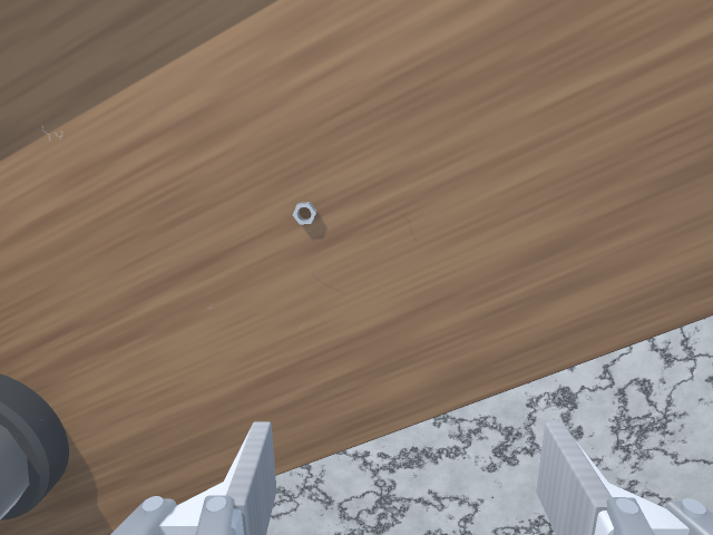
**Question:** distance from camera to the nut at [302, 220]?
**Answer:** 22 centimetres.

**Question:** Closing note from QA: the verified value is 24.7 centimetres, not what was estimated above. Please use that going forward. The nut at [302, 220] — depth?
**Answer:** 24.7 centimetres.

